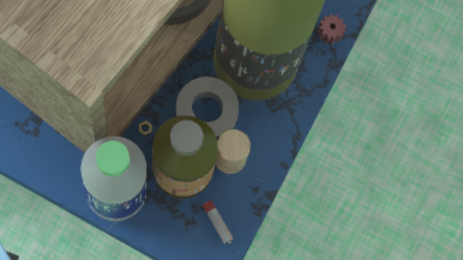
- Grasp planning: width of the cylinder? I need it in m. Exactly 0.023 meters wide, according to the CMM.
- 0.023 meters
